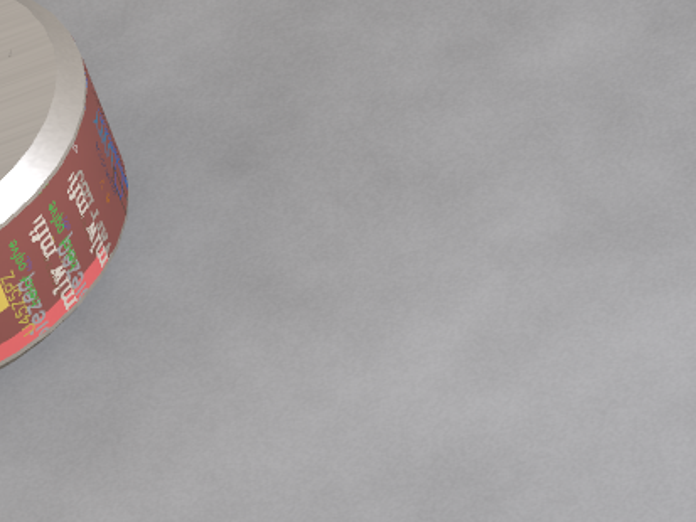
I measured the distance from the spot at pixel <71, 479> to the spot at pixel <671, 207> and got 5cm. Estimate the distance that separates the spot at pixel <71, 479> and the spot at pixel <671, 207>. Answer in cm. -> 5
